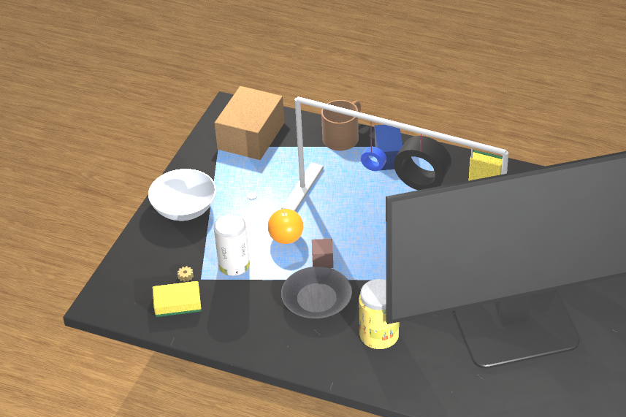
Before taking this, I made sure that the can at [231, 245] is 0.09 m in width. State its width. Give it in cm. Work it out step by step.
Physical size ≈ 9.0 cm, as given
So the width is 9.0 cm.
